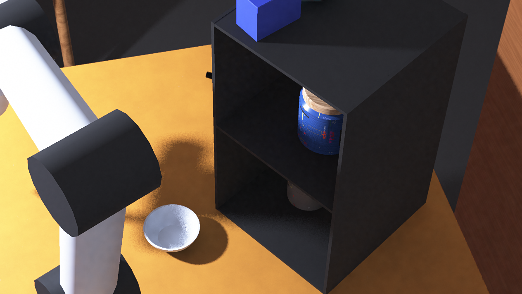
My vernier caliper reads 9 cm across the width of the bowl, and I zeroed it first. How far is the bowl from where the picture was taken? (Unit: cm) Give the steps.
Real size = 9.0 cm (from the question)
Opposite edges: (143, 228), (199, 228)
Size in pixels = 199 - 143 = 56 px
Focal length ≈ 1040 px
Depth = focal length · real size / size in pixels = 1040 · 9.0 / 56 = 167.1 cm
